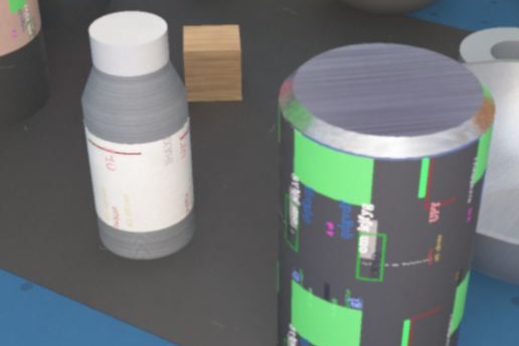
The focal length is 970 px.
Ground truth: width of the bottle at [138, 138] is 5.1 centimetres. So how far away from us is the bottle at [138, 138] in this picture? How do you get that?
Actual span = 5.1 cm (given)
Edge pixels: (86, 141), (188, 128)
Span in pixels = √((188 - 86)² + (141 - 128)²) = 103 px
Distance from the camera = focal length · actual span / span in pixels = 970 · 5.1 / 103 = 48.0 cm
